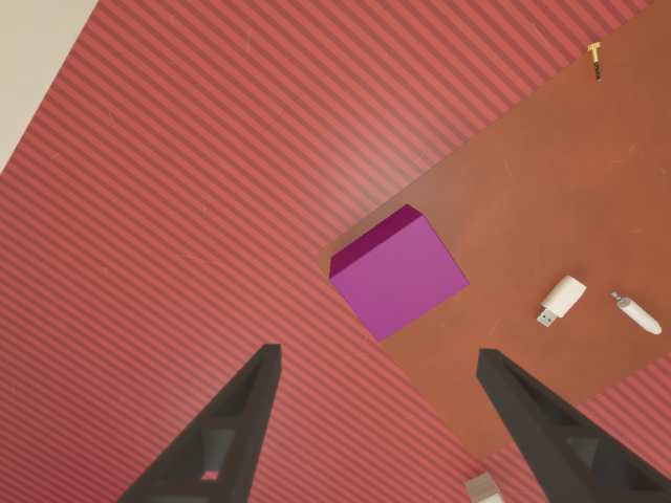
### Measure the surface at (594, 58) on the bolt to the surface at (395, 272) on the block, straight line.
Roughly 19.7 centimetres

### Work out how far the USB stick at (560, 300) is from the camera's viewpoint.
Roughly 27.4 centimetres

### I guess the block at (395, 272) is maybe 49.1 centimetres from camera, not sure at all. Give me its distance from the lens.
Roughly 22.5 centimetres

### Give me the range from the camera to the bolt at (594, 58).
Roughly 23.7 centimetres

